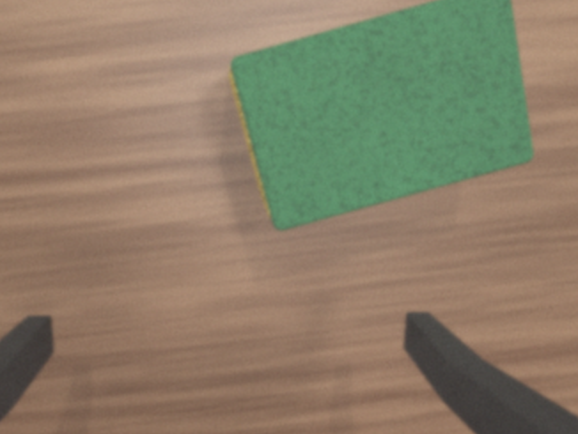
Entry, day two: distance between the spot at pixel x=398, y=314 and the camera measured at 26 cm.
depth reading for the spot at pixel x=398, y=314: 26 cm
